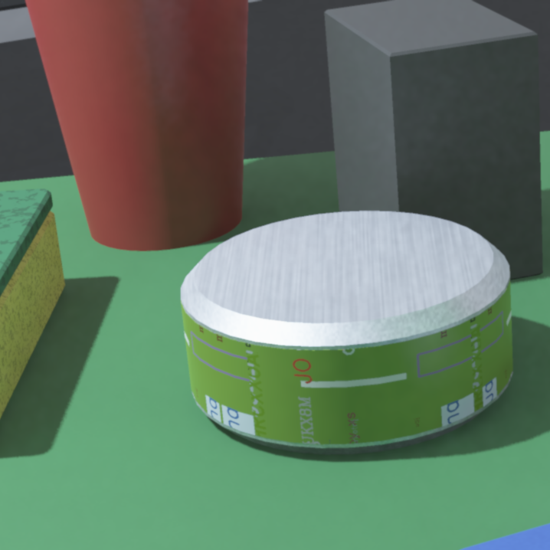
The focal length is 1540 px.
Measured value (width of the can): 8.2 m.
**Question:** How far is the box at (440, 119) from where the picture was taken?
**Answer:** around 44.2 centimetres

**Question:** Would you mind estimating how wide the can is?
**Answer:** About 8.2 centimetres, going by the photo. Is 8.2 m a typo?

